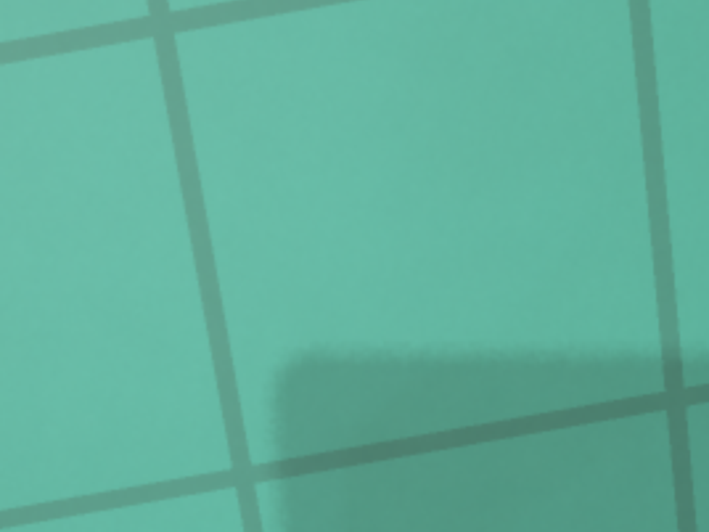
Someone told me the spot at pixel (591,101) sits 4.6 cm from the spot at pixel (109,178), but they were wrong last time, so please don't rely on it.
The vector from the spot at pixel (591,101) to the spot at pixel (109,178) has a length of 5.8 cm.
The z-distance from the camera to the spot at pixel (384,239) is 14.1 cm.
